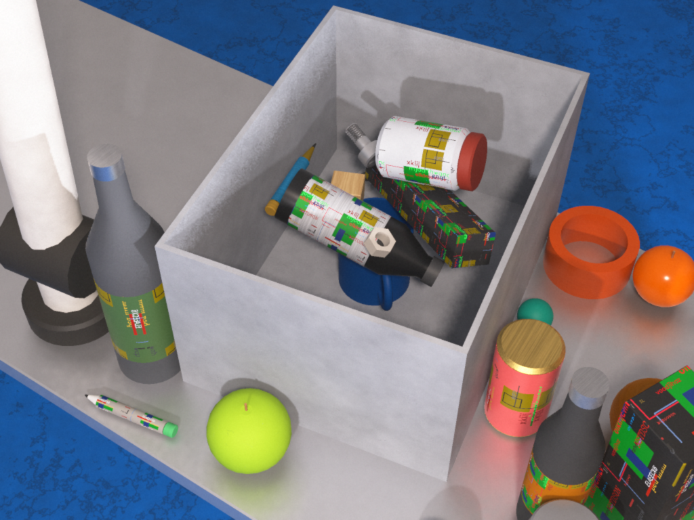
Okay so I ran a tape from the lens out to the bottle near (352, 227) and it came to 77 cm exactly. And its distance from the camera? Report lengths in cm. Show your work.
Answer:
Depth = 77.0 cm (from the question)
Answer: 77.0 cm
